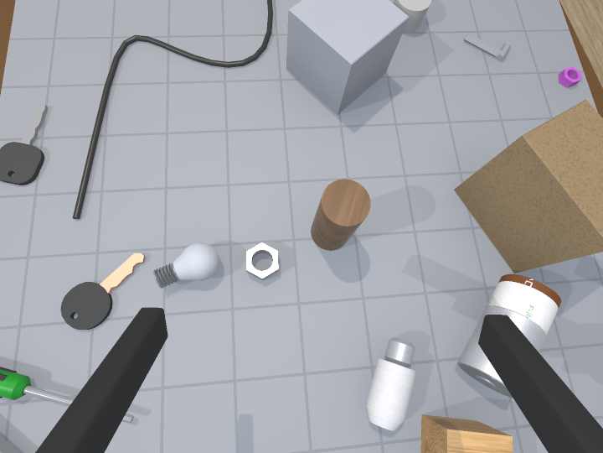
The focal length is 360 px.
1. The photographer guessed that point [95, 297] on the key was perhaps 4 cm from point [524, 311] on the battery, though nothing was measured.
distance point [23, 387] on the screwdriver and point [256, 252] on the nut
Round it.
14 cm
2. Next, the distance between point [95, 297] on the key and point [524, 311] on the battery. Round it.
24 cm
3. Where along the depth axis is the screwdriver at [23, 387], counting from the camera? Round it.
19 cm
